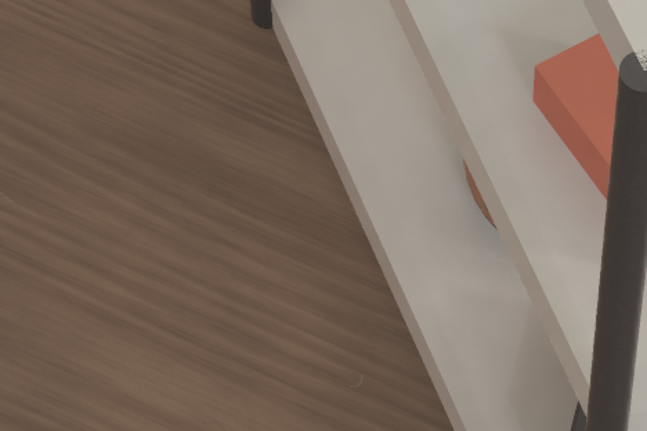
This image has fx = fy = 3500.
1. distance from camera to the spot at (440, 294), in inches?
37.6 inches
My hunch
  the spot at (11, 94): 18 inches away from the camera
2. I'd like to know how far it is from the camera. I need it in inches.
39.7 inches
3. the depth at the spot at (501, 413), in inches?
36.8 inches
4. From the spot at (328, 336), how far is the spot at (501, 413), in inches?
2.3 inches
